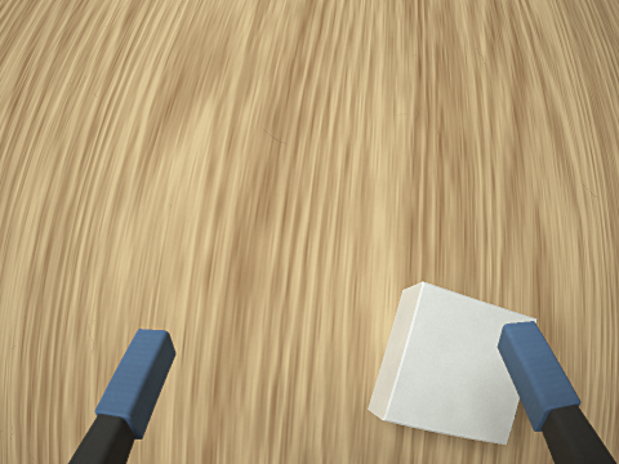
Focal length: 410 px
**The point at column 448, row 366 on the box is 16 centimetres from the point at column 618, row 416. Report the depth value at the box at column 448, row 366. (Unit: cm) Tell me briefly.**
Depth: 17 centimetres.

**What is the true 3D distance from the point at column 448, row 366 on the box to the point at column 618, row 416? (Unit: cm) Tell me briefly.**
You said it's 16 centimetres.

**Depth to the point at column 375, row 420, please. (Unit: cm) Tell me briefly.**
19.2 centimetres.

